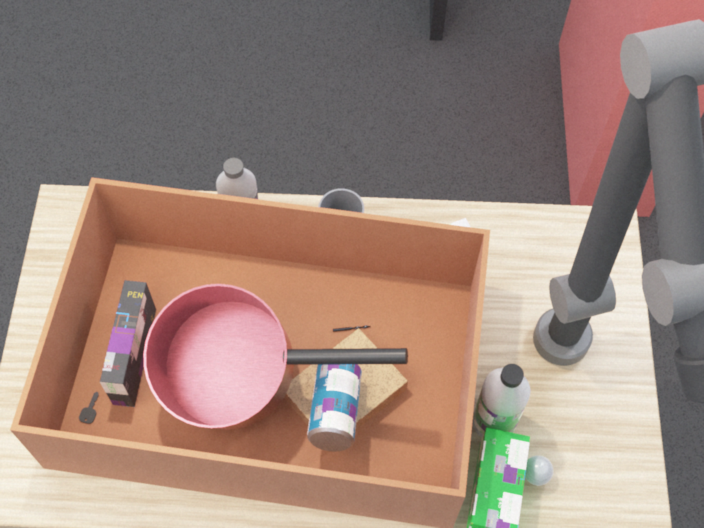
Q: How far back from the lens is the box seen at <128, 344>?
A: 1.46 m
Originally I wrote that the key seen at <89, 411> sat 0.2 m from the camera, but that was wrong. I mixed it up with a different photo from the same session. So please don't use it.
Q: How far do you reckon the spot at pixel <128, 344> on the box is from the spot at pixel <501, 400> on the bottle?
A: 0.54 m
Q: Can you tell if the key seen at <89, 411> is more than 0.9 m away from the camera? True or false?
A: true
